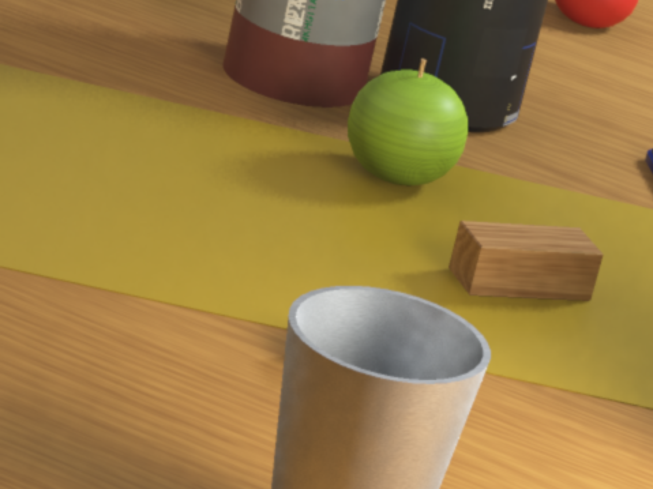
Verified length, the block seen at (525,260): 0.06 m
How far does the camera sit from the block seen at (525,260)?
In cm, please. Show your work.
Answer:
Physical size = 6.0 cm (from the question)
Edges: (452, 257), (599, 265)
Size in the image = √((599 - 452)² + (265 - 257)²) = 147 px
Focal length ≈ 2540 px
Depth = focal length · physical size / size in the image = 2540 · 6.0 / 147 = 103.7 cm
